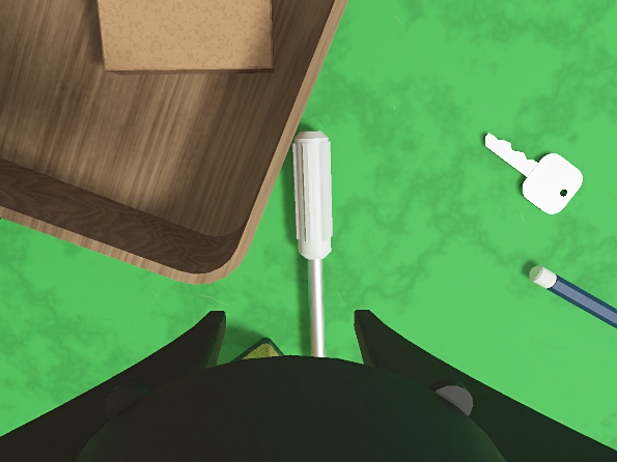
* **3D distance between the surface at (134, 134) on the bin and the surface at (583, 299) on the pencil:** 24.1 cm.
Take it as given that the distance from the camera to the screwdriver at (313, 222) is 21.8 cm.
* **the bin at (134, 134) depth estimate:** 21.7 cm.
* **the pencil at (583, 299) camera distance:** 24.5 cm.
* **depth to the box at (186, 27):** 18.7 cm.
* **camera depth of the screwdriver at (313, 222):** 21.8 cm.
